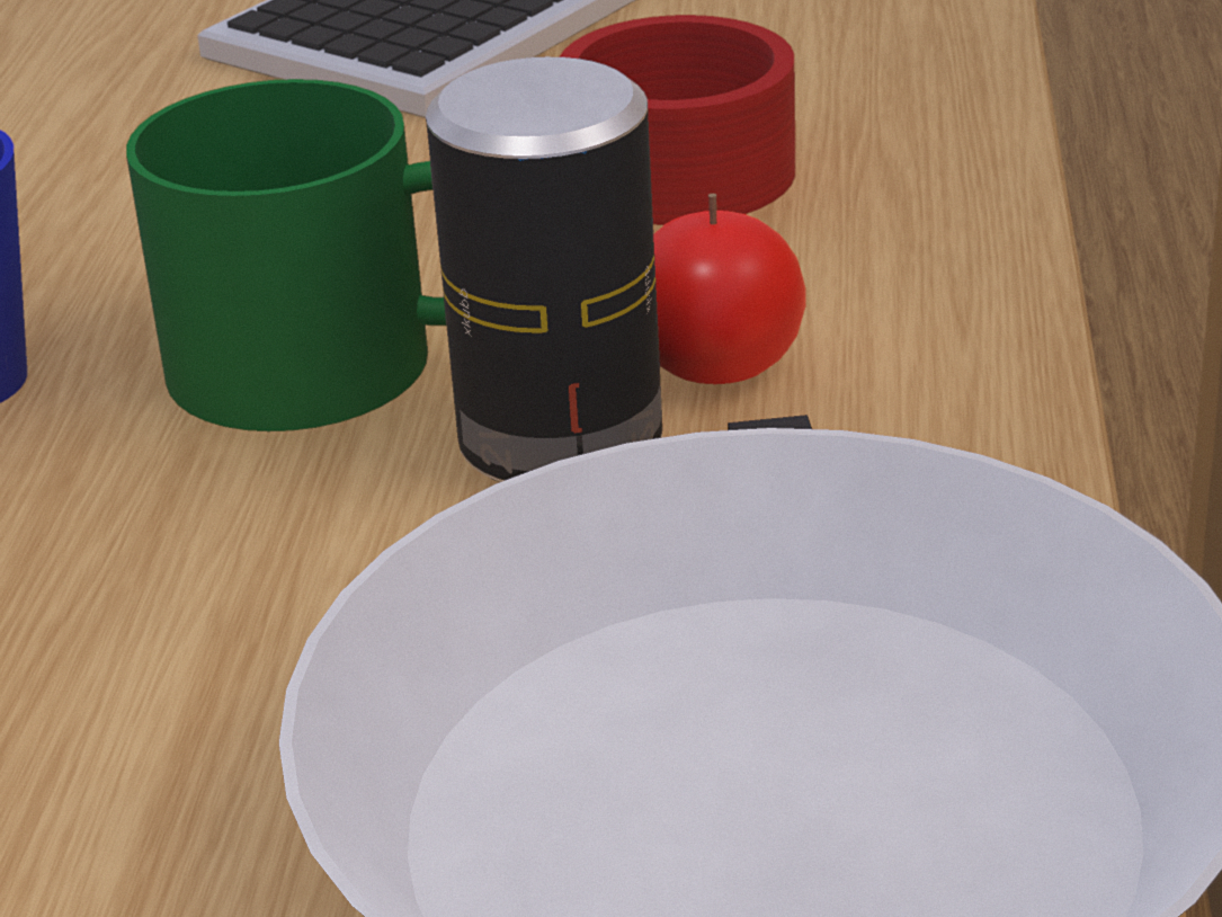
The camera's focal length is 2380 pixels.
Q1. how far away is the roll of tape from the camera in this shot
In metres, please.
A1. Approximately 0.881 m.

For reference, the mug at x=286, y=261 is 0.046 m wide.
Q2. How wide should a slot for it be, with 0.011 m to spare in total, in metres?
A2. It works out to 0.057 m.

